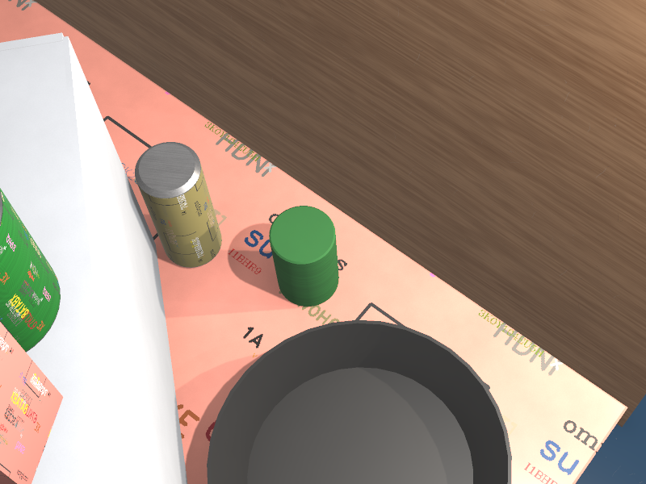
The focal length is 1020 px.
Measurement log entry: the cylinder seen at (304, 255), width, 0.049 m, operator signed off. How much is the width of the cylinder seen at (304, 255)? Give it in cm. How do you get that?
Actual size = 4.9 cm, as given
Answer: 4.9 cm
